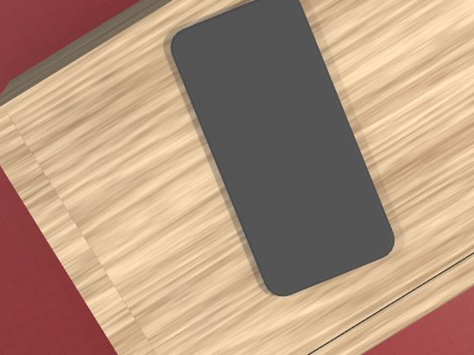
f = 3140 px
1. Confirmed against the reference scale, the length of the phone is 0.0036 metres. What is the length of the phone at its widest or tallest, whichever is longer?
Roughly 0.15 metres. The 0.0036 metres figure must have the wrong number or unit.
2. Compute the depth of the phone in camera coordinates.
1.61 metres
